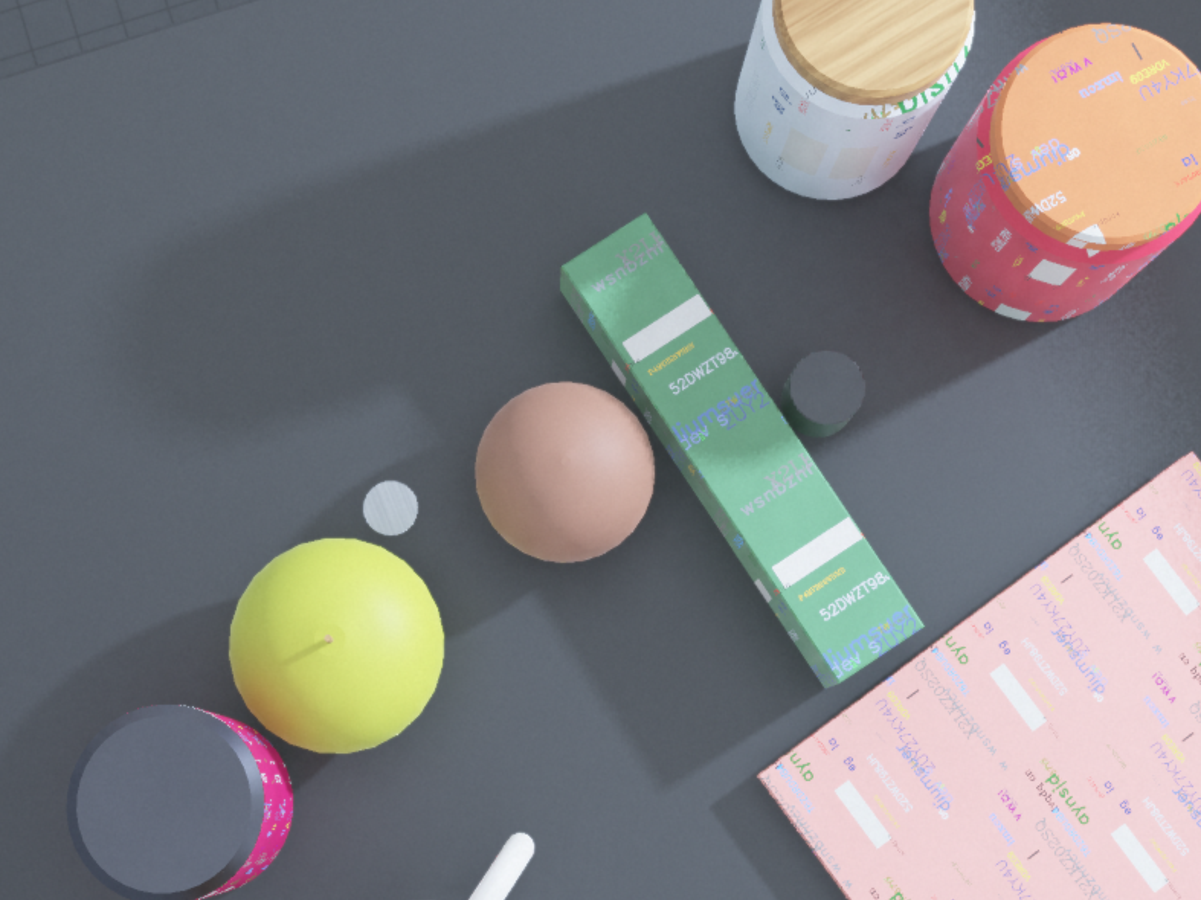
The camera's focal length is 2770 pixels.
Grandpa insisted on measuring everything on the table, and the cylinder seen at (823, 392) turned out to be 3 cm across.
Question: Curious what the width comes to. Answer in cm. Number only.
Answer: 3

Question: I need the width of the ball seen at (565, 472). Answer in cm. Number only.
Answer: 6

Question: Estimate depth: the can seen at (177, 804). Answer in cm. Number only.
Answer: 83

